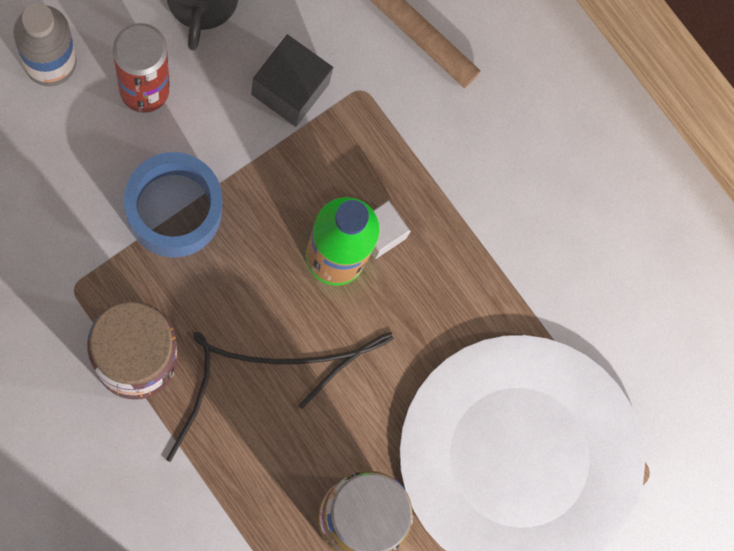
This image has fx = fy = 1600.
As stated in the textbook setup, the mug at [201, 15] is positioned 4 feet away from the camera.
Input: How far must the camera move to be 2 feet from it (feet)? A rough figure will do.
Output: 2 feet.
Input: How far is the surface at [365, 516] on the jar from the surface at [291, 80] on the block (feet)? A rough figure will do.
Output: Roughly 1 foot.
